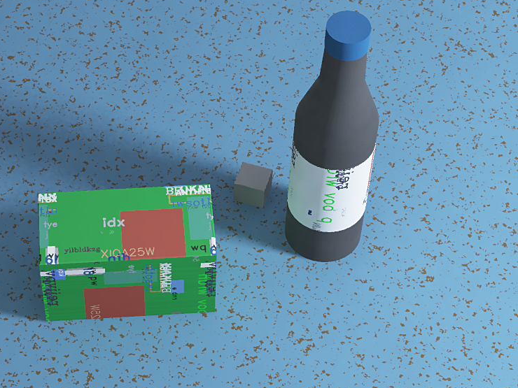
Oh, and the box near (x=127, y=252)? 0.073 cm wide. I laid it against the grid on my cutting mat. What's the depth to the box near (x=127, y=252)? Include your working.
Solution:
0.073 cm can't be right, so I'll go by the picture.
True size ≈ 12.7 cm
Edge pixels: (39, 257), (215, 247)
Size in the image = √((215 − 39)² + (257 − 247)²) = 176 px
Focal length ≈ 1590 px
Distance = focal length × true size / size in the image = 1590 × 12.7 / 176 = 114.7 cm
